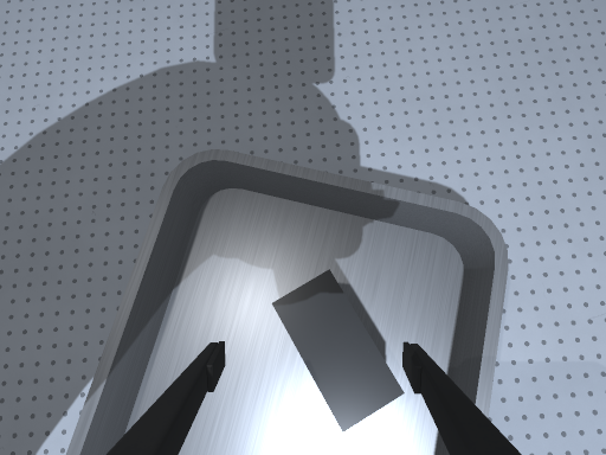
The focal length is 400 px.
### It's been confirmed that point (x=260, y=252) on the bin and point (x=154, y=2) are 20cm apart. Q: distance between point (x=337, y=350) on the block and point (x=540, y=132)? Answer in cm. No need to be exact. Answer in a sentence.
A string stretched from point (x=337, y=350) on the block to point (x=540, y=132) would measure 19cm.

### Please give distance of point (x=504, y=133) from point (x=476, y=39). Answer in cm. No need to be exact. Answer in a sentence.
The direct distance between point (x=504, y=133) and point (x=476, y=39) works out to 7cm.

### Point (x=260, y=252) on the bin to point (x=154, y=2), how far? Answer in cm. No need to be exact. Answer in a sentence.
The vector from point (x=260, y=252) on the bin to point (x=154, y=2) has a length of 20cm.

